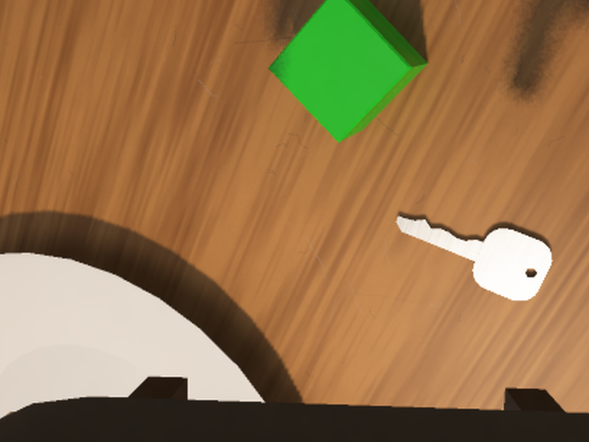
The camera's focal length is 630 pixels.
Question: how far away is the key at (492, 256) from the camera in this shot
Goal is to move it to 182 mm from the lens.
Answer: ~221 mm.

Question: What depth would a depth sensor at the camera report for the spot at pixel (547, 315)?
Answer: ~223 mm.

